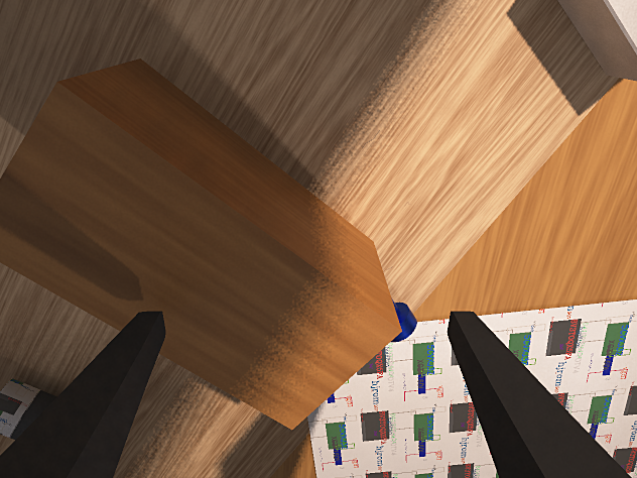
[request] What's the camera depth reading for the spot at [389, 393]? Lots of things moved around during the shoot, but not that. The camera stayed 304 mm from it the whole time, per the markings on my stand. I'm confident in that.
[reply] 304 mm
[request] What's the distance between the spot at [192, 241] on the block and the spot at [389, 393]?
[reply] About 196 mm
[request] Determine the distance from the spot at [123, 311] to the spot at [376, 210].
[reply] About 134 mm
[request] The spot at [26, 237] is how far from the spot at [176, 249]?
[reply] About 51 mm
